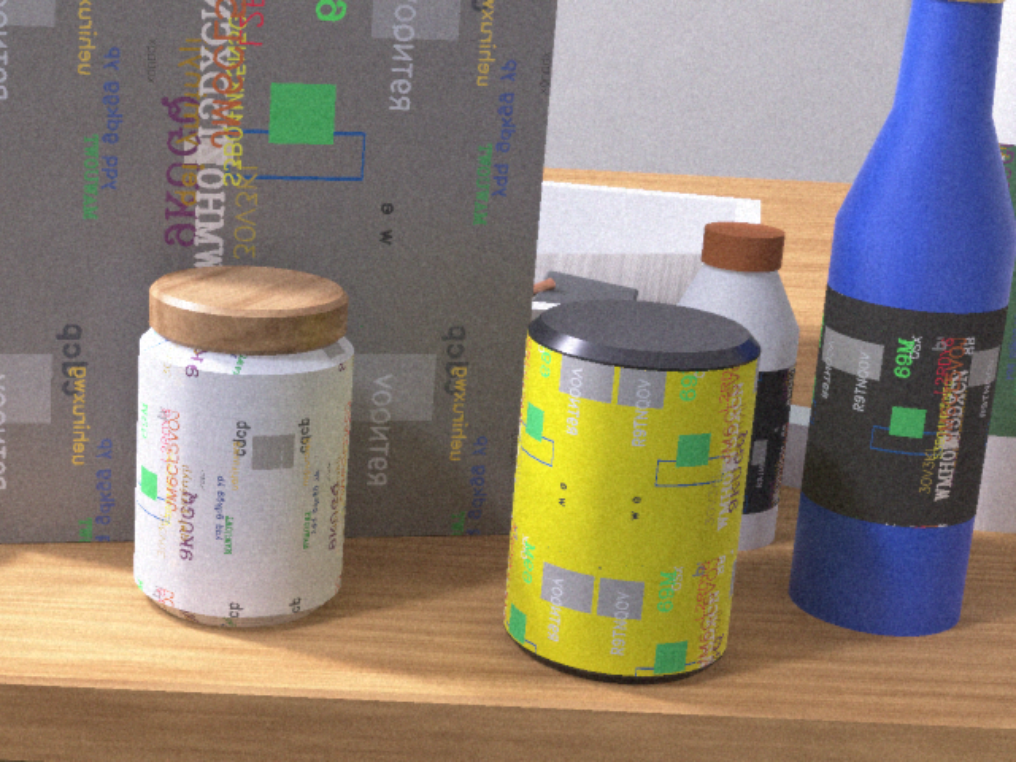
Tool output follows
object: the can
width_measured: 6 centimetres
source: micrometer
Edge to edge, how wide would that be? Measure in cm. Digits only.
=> 6
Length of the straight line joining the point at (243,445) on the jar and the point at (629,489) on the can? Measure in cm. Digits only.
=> 10
